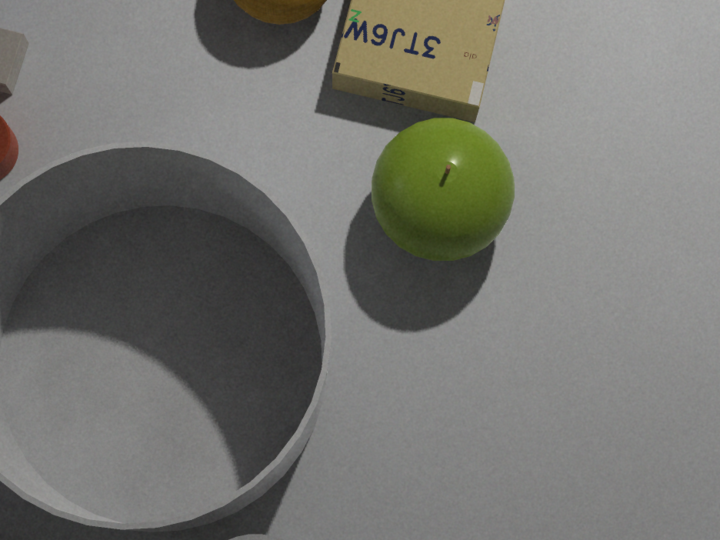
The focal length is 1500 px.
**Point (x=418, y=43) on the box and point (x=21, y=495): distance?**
0.349 meters

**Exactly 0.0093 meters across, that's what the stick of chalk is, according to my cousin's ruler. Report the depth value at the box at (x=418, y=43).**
0.885 meters

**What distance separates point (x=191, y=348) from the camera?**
0.872 meters

